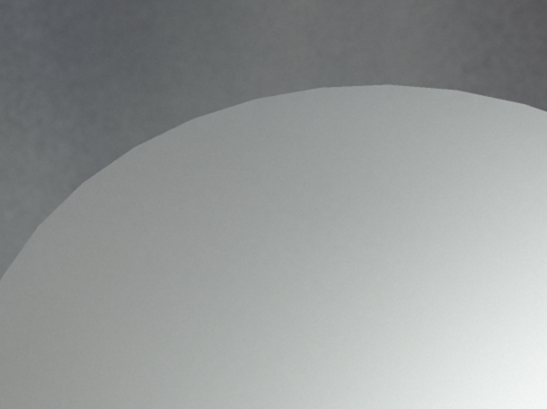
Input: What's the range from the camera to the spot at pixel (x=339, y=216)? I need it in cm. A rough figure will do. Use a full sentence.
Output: Along the camera's viewing axis, the spot at pixel (x=339, y=216) is 43 cm out.
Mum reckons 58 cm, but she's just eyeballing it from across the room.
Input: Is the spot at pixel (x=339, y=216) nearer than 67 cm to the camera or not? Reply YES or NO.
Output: YES
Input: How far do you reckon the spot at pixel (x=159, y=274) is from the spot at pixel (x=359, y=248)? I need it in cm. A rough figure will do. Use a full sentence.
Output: Taking depth into account, the spot at pixel (x=159, y=274) and the spot at pixel (x=359, y=248) are 4 cm apart.
